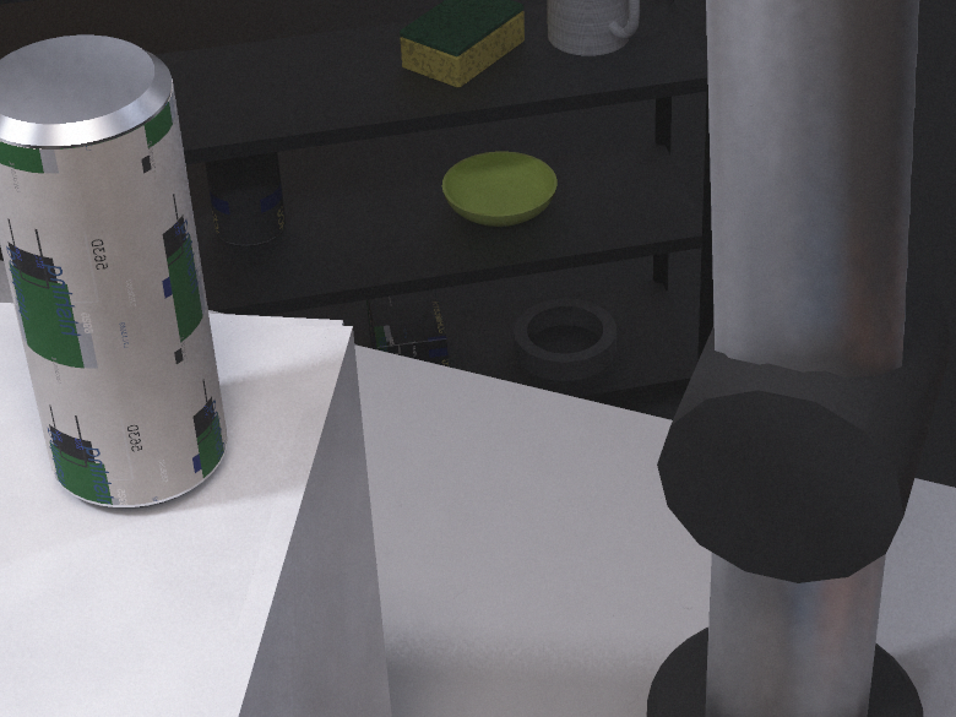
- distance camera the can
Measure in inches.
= 21.9
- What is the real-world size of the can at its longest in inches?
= 5.5
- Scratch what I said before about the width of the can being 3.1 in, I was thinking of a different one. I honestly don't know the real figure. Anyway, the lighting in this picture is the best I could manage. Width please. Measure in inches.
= 2
